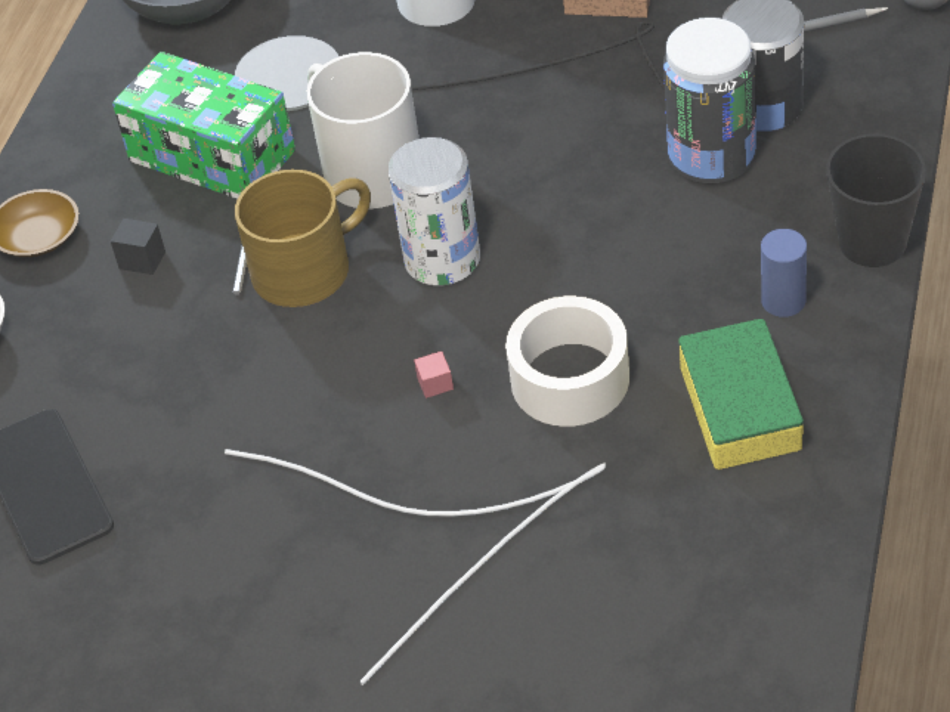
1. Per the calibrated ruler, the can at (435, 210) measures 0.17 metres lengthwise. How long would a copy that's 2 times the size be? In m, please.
0.34 metres.
